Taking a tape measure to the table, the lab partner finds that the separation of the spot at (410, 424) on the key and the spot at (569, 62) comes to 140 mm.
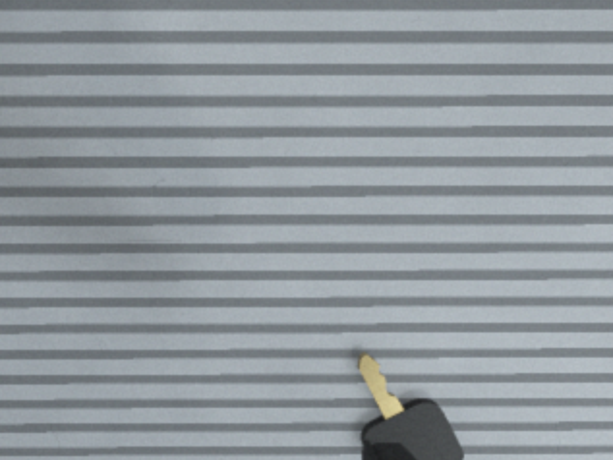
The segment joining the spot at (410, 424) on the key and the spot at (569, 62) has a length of 140 mm.
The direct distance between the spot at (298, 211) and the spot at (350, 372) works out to 66 mm.
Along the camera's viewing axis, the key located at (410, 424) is 223 mm out.
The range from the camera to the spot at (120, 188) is 199 mm.
